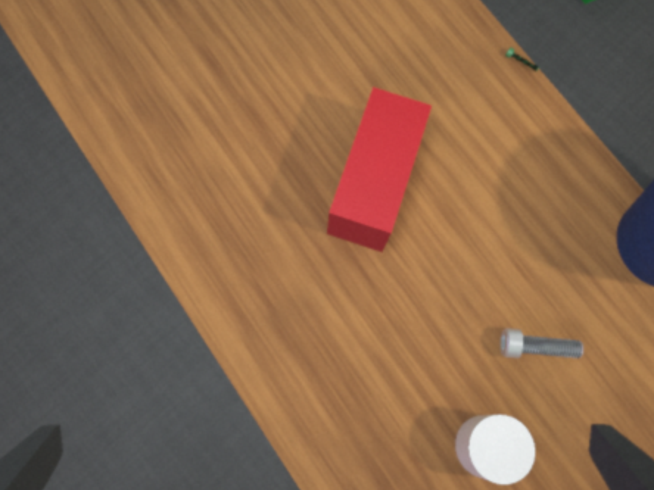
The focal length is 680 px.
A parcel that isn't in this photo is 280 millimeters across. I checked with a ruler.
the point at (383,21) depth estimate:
423 millimeters
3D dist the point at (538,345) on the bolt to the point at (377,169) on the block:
126 millimeters
